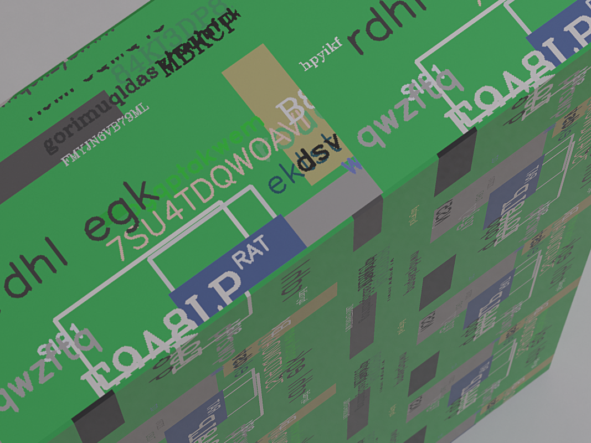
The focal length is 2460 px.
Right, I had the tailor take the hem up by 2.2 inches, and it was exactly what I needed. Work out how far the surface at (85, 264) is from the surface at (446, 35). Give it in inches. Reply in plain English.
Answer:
~3.1 inches
